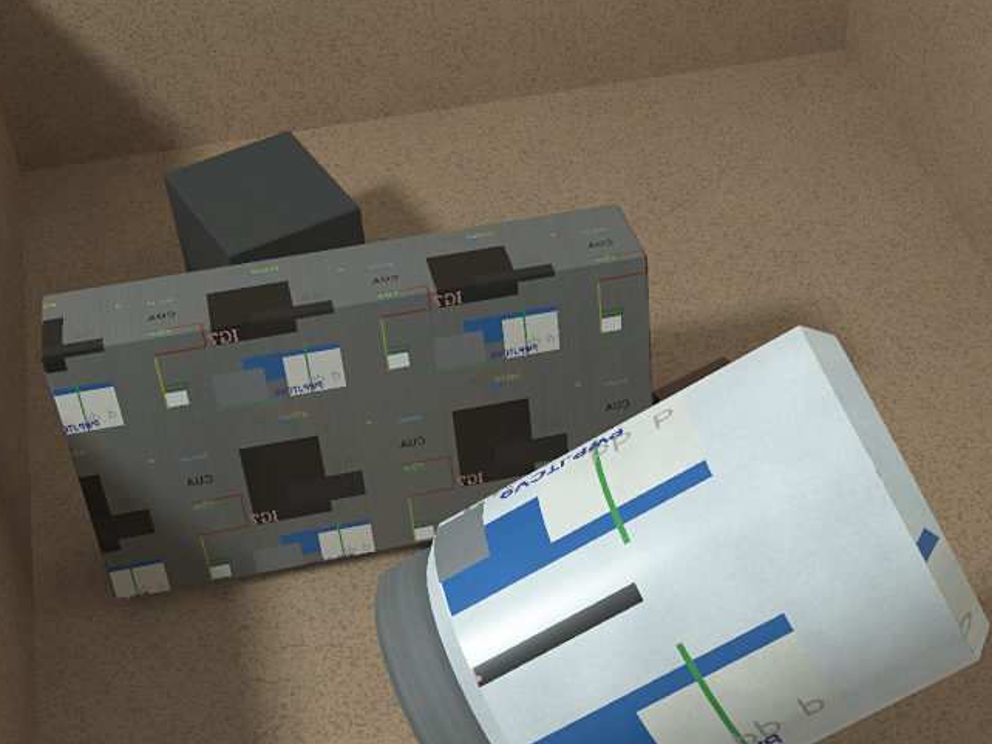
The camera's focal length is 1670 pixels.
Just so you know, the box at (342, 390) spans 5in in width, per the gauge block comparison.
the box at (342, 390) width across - 5in
